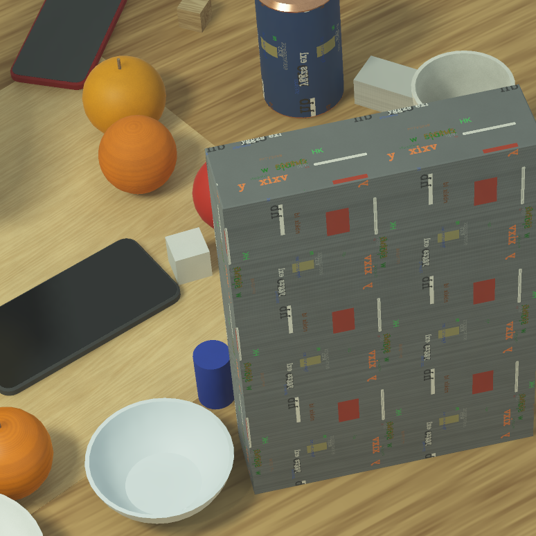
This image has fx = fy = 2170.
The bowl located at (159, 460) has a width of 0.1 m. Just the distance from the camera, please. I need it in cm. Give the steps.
Real size ≈ 10.0 cm (your figure)
Opposite edges: (85, 460), (233, 460)
Size in pixels = 233 - 85 = 148 px
Distance from the camera = focal length · real size / size in pixels = 2170 · 10.0 / 148 = 146.6 cm
